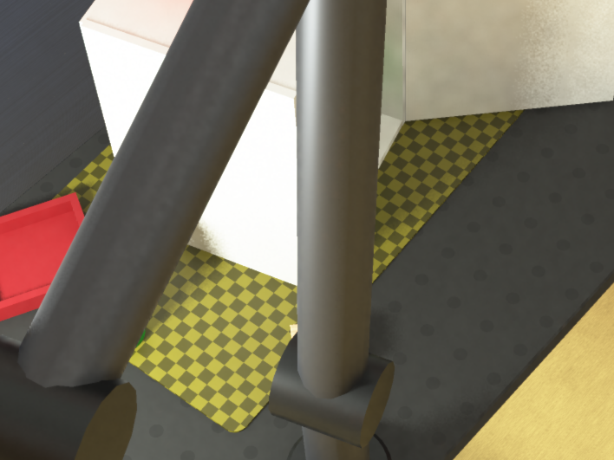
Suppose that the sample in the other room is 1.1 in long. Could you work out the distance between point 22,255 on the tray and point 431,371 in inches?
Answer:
About 16.6 in
